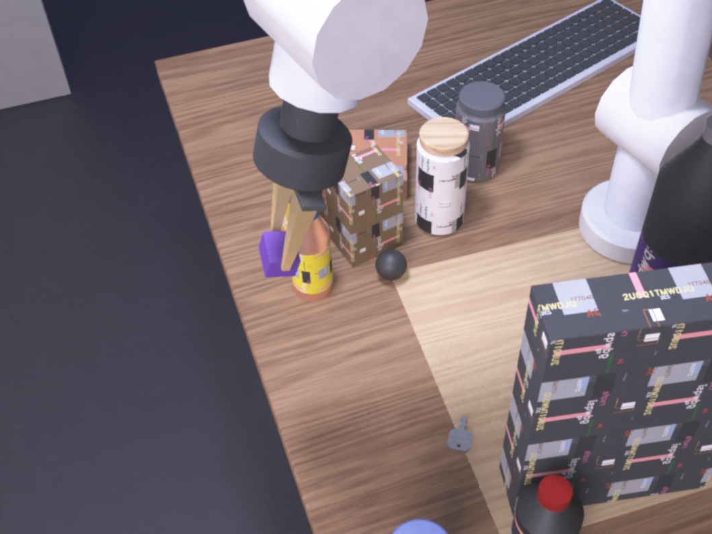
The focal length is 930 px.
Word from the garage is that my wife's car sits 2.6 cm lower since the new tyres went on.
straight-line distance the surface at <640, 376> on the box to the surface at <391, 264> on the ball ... 42 cm
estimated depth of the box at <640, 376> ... 79 cm
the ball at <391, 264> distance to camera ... 114 cm
